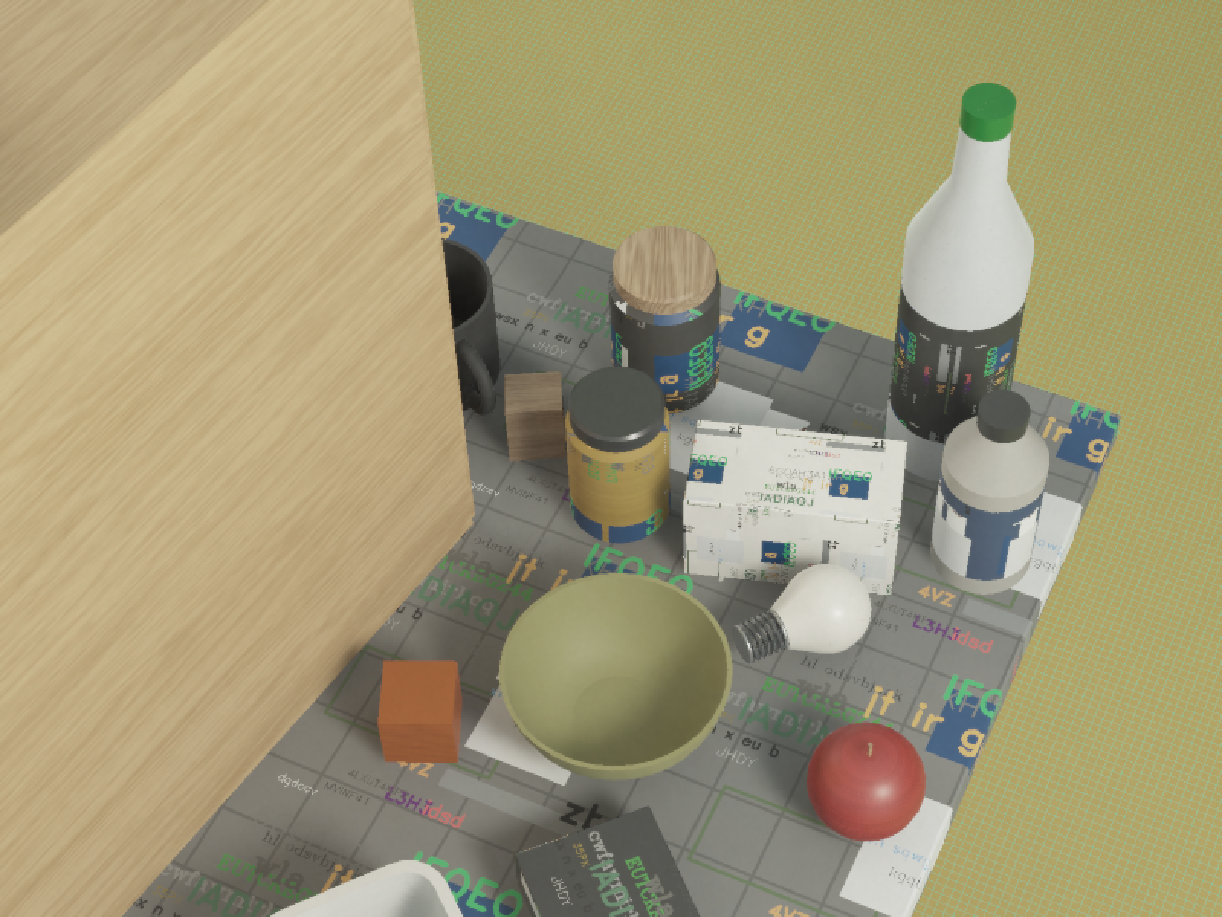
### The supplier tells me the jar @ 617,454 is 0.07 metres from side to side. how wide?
0.07 metres wide.

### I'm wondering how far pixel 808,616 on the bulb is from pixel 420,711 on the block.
It comes to 0.27 metres.

